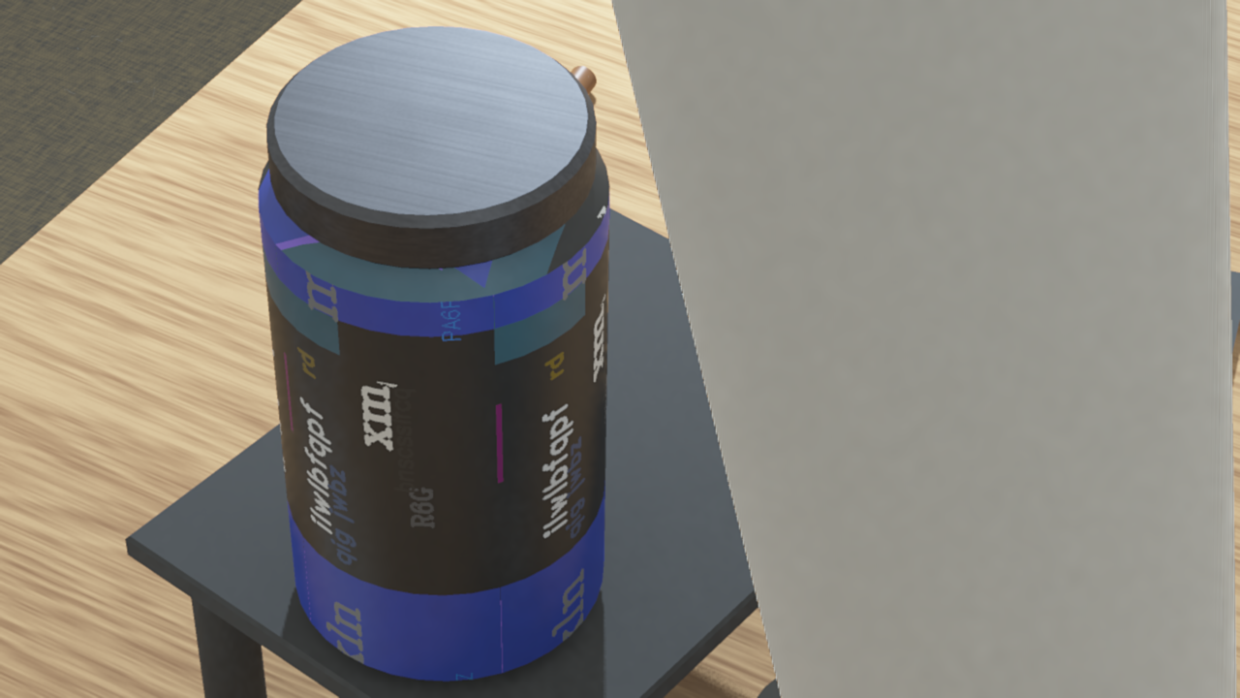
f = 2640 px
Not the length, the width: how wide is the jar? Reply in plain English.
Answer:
I'd put it at 7.7 cm.
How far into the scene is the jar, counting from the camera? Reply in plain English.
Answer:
It's about 57.6 cm away.
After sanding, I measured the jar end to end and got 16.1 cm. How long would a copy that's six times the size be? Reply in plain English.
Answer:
That comes to 96.6 cm.
